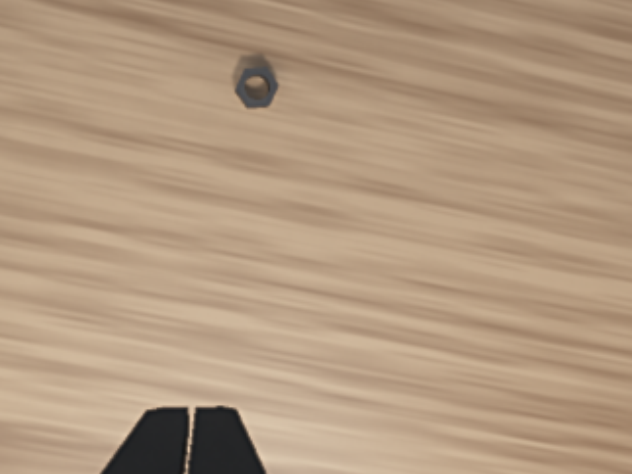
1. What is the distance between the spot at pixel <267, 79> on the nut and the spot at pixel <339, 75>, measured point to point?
3.3 centimeters.
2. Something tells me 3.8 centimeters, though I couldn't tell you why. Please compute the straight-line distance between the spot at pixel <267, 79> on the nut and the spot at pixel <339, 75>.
3.3 centimeters.
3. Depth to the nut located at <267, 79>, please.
30.4 centimeters.
